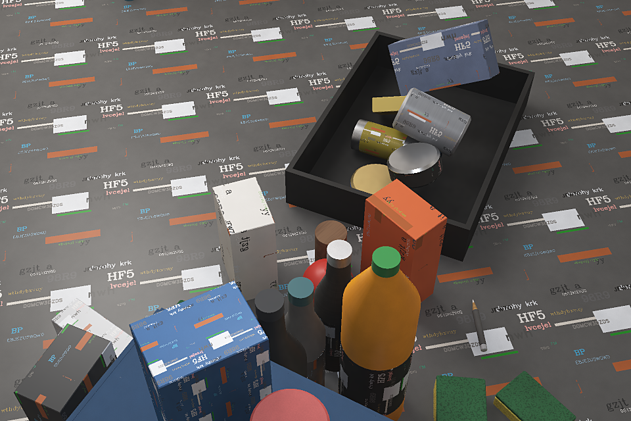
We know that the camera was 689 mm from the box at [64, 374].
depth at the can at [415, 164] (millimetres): 950
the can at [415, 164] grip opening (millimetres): 62
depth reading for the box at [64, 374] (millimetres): 689
